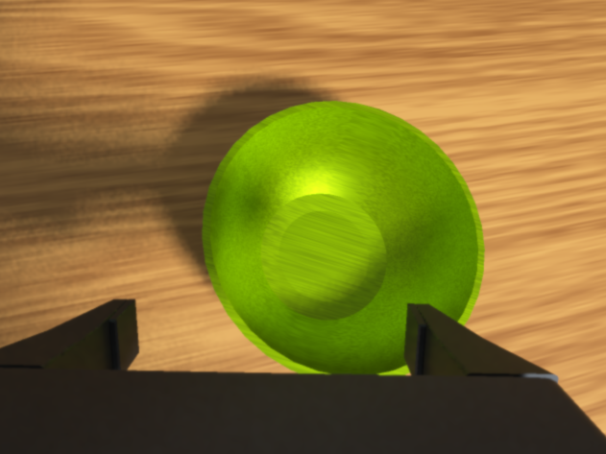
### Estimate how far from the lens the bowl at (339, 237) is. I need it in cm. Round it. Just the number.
24

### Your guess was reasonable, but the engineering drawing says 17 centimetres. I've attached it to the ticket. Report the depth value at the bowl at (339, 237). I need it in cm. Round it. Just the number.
17

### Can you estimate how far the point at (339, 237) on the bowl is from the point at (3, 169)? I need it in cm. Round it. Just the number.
11

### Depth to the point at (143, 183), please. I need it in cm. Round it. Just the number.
16

